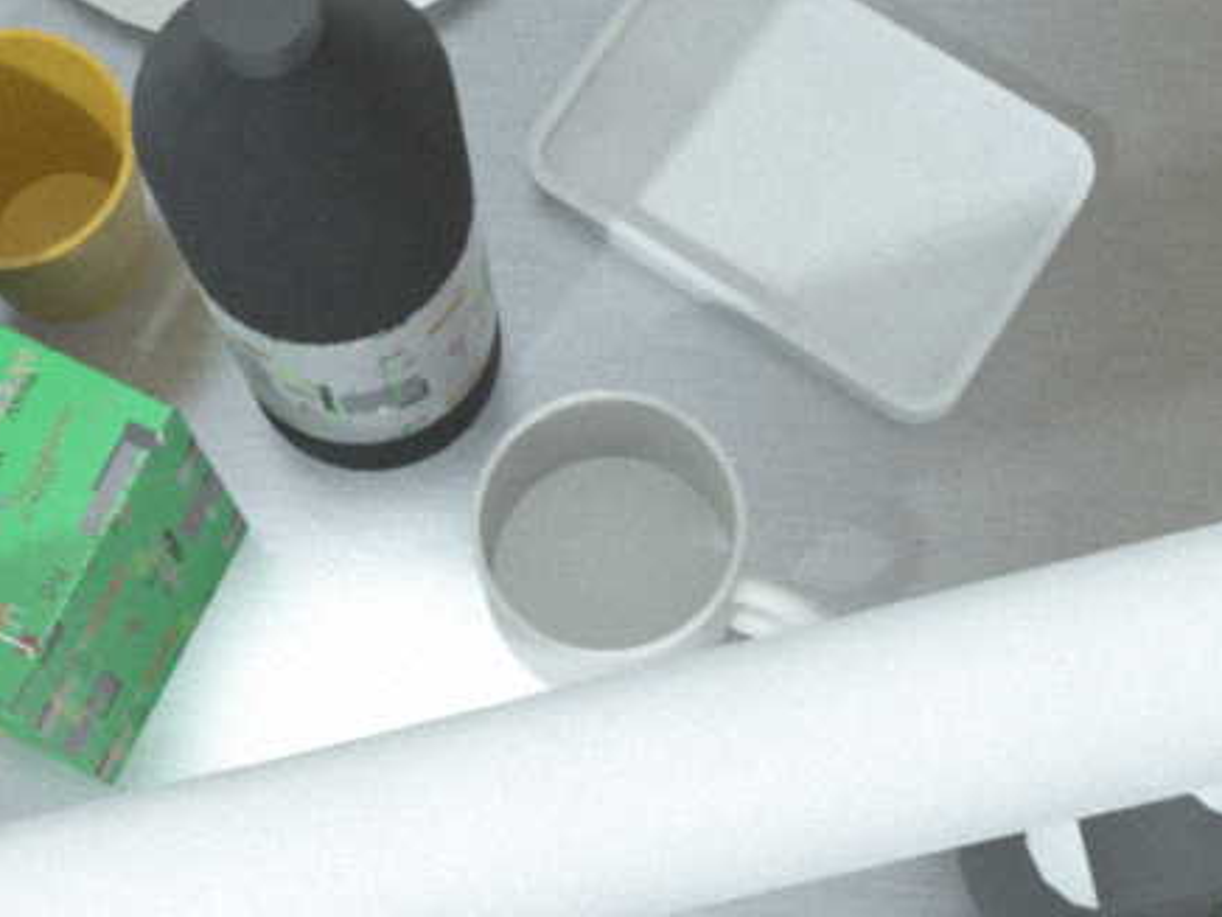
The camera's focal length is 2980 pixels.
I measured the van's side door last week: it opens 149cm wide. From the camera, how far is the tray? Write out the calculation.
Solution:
Actual span ≈ 17.3 cm
Opposite edges: (600, 37), (1022, 298)
Span in the image = √((1022 − 600)² + (298 − 37)²) = 496 px
Depth = focal length × actual span ÷ span in the image = 2980 × 17.3 ÷ 496 = 103.9 cm
